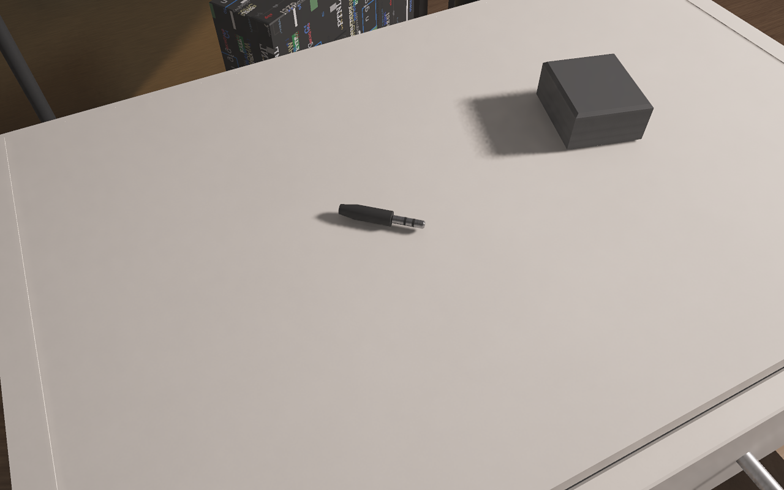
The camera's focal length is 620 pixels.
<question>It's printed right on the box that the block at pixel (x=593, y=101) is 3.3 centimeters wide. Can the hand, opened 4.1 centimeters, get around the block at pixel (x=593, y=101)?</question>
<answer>Yes</answer>
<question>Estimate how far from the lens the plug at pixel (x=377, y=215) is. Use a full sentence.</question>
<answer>The plug at pixel (x=377, y=215) is at a depth of 18.9 centimeters.</answer>
